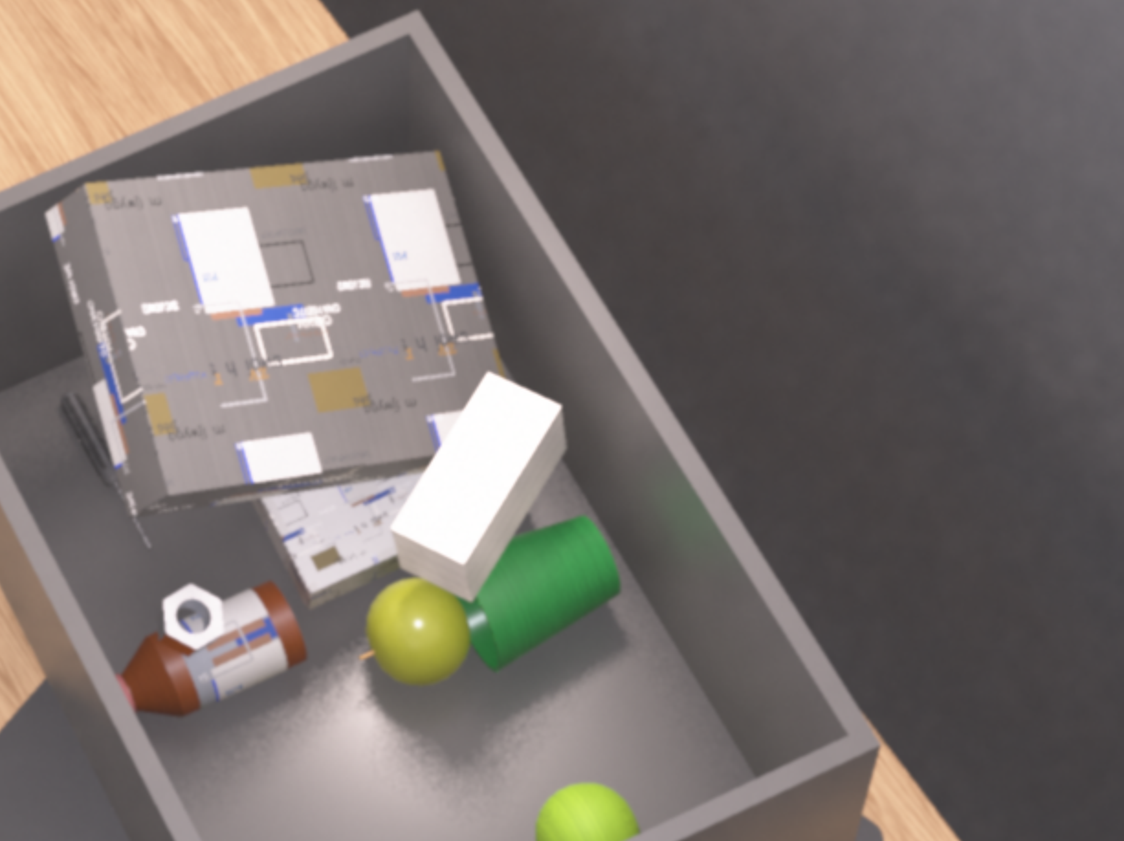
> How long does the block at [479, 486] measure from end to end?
Probably 0.4 feet.
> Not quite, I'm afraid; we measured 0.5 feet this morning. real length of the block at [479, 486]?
From what you told me, 0.5 feet.
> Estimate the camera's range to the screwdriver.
9.1 feet from the camera.
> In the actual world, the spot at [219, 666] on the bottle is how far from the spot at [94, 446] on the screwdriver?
0.8 feet
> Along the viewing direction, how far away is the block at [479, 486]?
The camera is 8.3 feet from the block at [479, 486].
